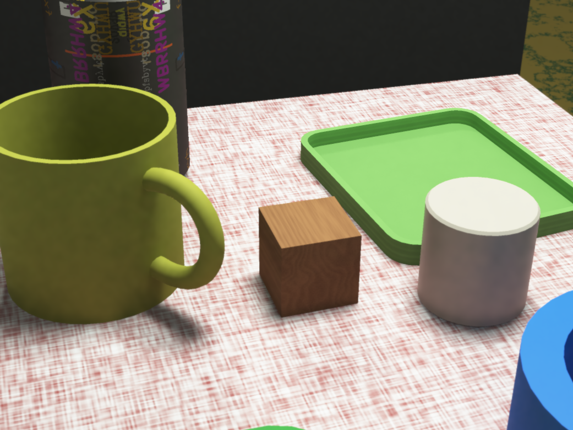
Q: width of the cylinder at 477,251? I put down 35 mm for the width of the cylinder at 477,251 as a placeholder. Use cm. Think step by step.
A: Depth ≈ 41.3 cm
Opposite edges: (421, 247), (533, 257)
Size in pixels = √((533 − 421)² + (257 − 247)²) = 112 px
Focal length ≈ 950 px
Physical size = depth × size in pixels ÷ focal length = 41.3 × 112 ÷ 950 = 4.9 cm
